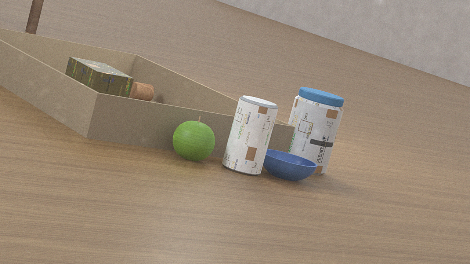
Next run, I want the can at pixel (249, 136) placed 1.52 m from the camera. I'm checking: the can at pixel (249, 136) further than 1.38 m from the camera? Yes
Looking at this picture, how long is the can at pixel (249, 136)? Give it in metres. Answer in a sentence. The true length of the can at pixel (249, 136), not its pixel size, is 0.13 m.
